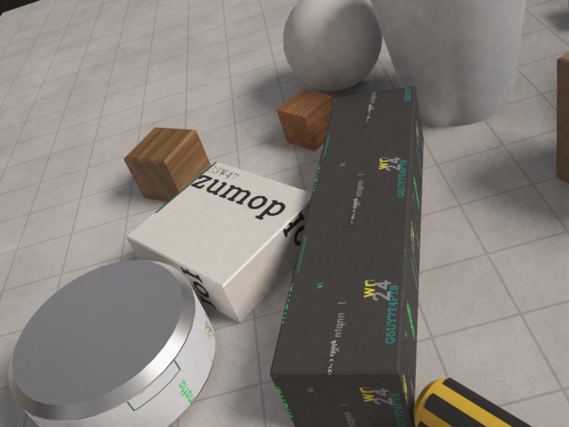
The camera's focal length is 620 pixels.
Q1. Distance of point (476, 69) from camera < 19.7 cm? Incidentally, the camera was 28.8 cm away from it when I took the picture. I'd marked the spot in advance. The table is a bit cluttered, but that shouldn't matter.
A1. no

